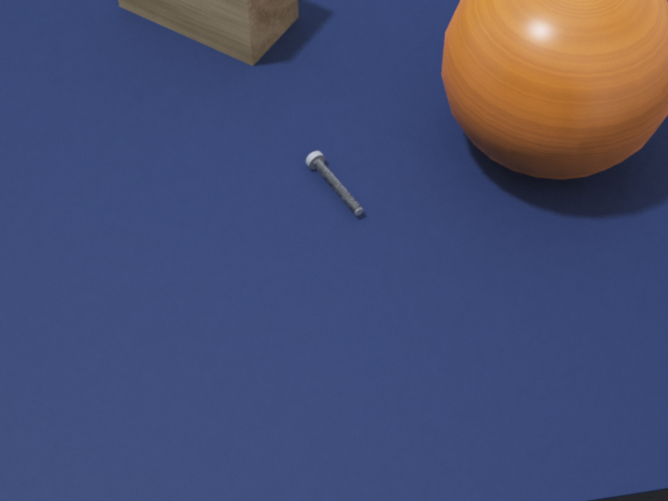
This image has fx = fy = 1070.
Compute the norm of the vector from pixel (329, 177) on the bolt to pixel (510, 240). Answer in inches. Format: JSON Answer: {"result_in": 2}
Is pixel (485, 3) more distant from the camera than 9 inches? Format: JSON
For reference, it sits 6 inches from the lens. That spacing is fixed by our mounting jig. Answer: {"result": false}
